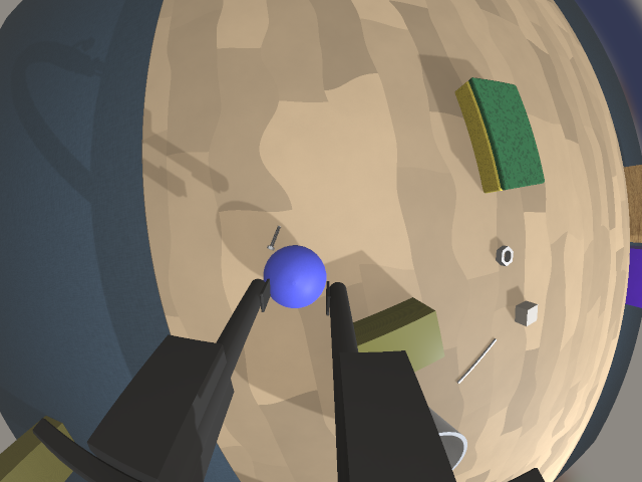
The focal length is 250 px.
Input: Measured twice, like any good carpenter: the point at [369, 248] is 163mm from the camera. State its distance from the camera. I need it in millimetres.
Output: 163
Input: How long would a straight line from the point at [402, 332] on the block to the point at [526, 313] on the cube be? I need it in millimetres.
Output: 137
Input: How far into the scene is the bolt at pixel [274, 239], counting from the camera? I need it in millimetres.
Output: 155
